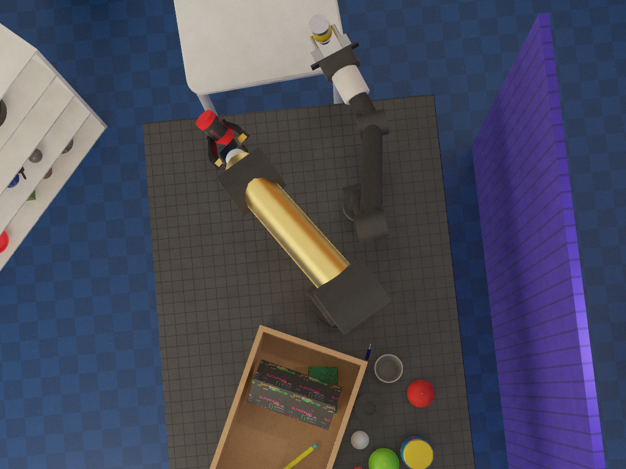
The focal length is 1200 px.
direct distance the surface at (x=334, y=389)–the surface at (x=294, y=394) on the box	0.1 m
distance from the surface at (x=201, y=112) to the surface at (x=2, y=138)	0.8 m
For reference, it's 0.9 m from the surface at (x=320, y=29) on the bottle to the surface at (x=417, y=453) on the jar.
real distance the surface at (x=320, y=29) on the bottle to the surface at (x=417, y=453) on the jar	0.9 m
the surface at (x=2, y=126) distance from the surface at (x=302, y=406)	1 m
